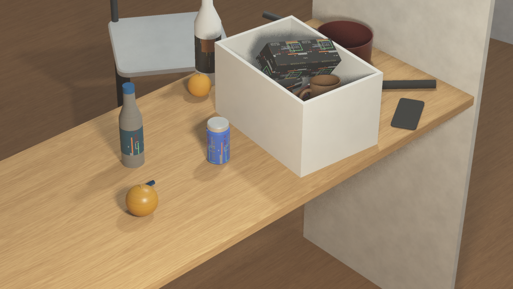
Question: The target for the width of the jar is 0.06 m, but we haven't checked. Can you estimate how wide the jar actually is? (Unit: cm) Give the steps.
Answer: Depth ≈ 289.7 cm
Endpoints: (206, 140), (229, 140)
Size in the image = 229 - 206 = 23 px
Focal length ≈ 1140 px
Real size = depth * size in the image / focal length = 289.7 * 23 / 1140 = 5.8 cm
